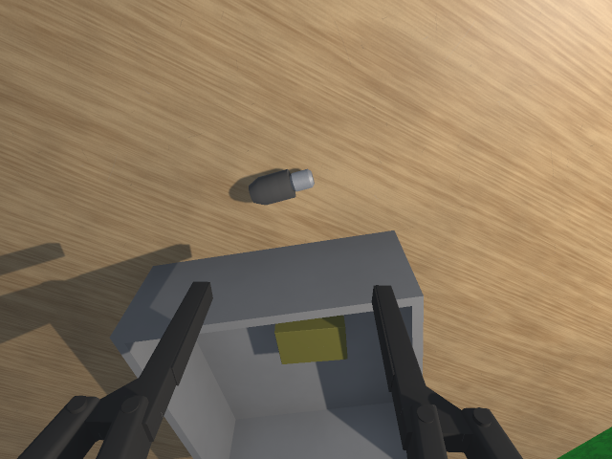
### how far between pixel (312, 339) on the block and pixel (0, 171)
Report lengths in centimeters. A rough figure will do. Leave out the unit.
24

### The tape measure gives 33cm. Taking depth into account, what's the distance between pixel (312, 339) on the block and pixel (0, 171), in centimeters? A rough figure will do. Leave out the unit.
33

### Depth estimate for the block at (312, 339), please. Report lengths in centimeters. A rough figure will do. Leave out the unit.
36

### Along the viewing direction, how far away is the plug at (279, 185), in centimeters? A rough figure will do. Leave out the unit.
28

